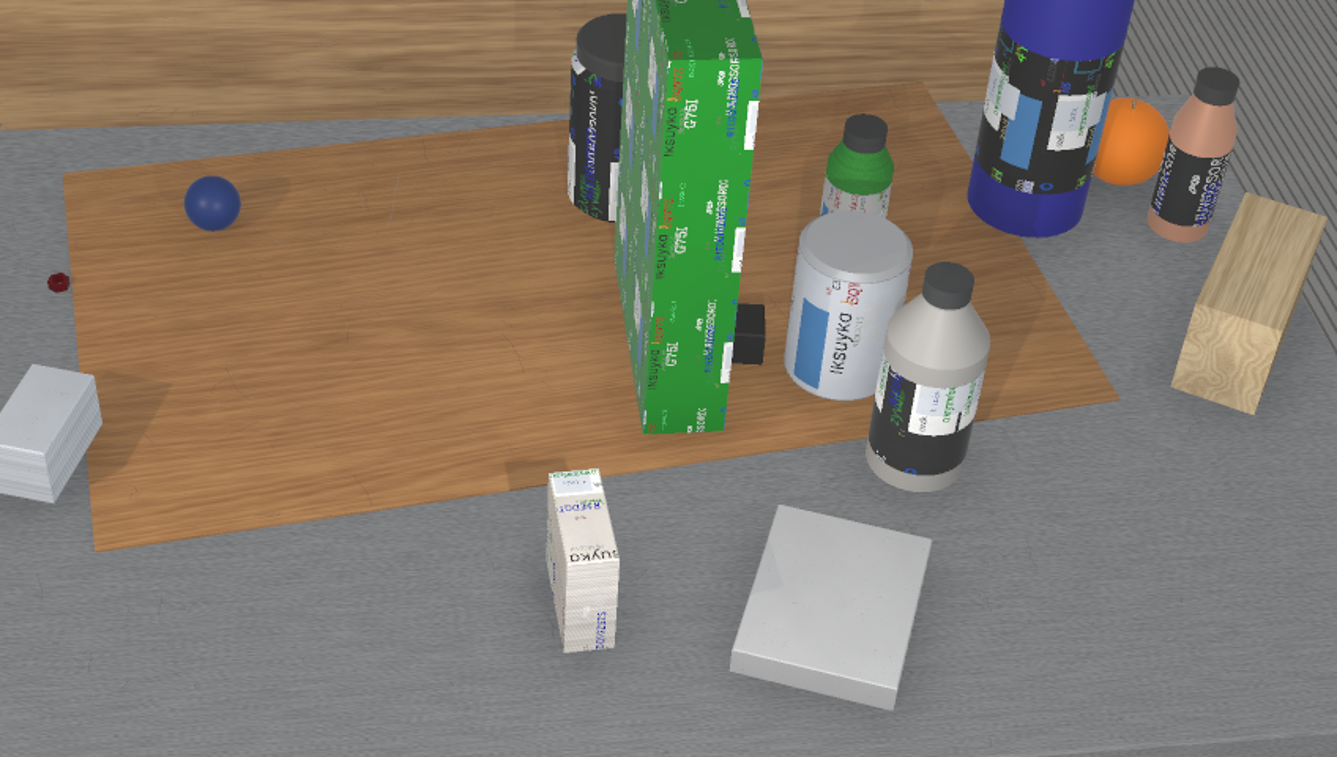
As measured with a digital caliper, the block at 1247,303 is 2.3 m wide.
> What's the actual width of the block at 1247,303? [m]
That 2.3 m doesn't fit this picture. I'd estimate 0.06 m.
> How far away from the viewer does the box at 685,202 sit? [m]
1.21 m
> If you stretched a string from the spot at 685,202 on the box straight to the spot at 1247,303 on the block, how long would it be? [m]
0.41 m
